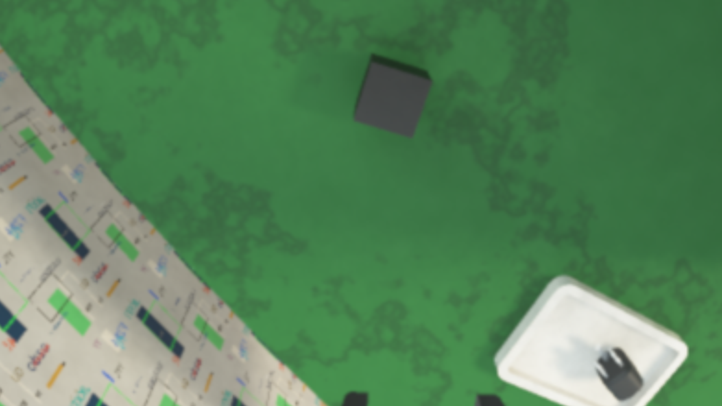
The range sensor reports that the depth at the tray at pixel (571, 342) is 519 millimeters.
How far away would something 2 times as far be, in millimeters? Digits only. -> 1038
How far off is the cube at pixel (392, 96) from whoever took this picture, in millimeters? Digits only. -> 401
